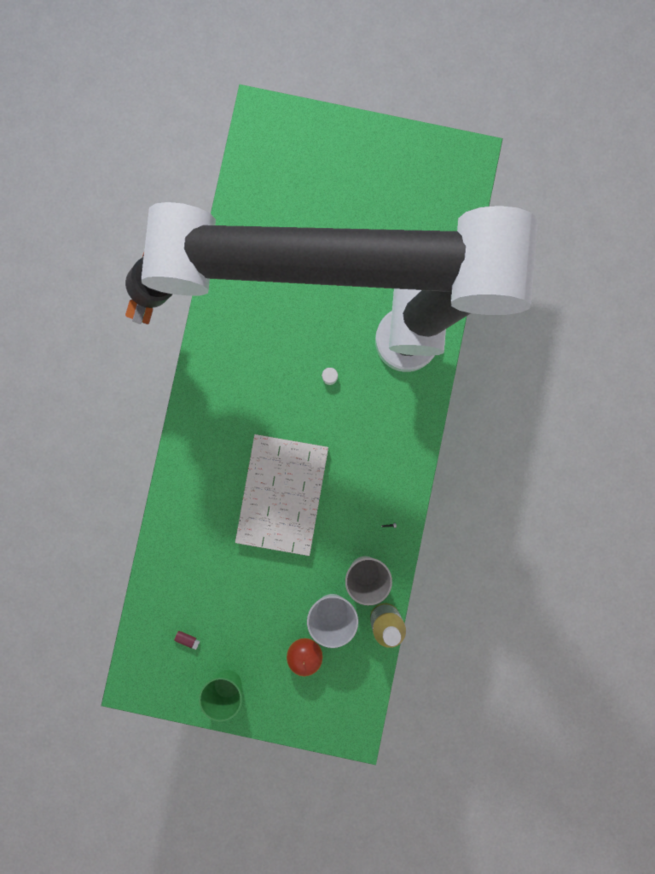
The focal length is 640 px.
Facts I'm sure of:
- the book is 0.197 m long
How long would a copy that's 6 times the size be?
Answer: 1.182 m.
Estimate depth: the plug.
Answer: 1.154 m.
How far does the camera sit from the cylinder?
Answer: 1.164 m.
